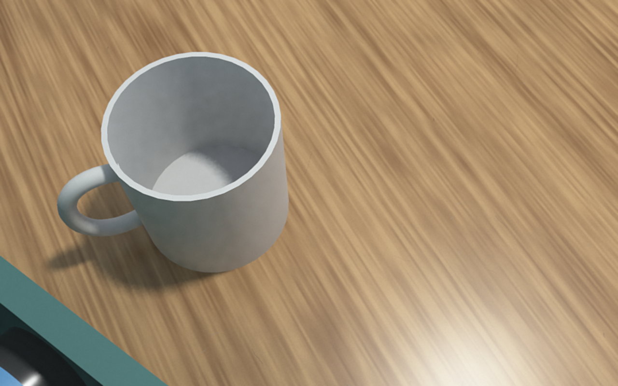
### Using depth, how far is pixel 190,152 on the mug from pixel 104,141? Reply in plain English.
approx 10.4 centimetres

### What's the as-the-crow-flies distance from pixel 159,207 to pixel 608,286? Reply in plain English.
That's roughly 26.3 centimetres.

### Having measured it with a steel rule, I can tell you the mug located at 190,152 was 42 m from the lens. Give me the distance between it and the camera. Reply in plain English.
I think there's been a mix-up: it looks like 42.5 centimetres, not 42 m.

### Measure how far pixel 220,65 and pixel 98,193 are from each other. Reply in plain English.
About 12.8 centimetres.

